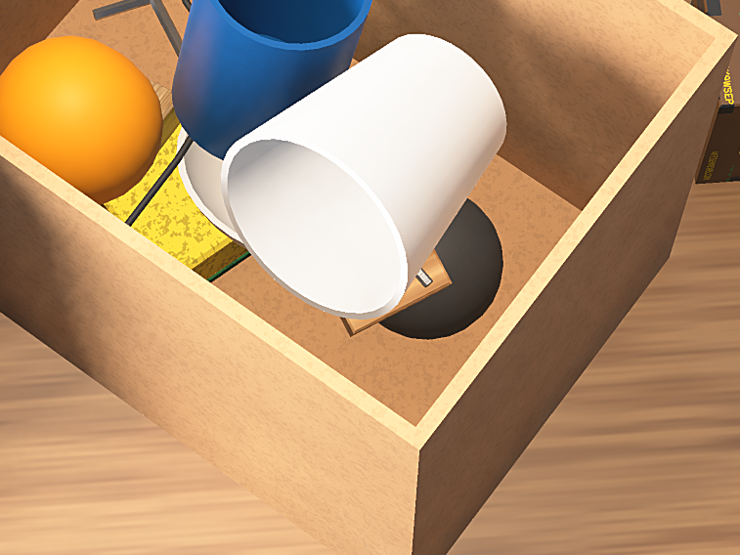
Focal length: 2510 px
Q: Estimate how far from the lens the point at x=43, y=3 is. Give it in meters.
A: 1.14 m
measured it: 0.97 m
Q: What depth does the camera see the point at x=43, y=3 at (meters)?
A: 0.97 m
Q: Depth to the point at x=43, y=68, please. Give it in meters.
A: 0.874 m
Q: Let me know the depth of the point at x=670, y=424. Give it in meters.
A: 0.937 m
